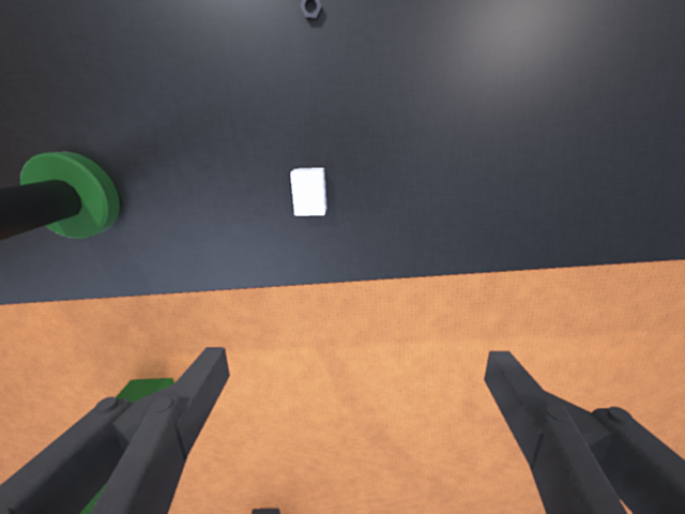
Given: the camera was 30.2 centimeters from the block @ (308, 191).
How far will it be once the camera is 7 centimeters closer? 23.2 centimeters
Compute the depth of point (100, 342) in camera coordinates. 129.4 centimeters
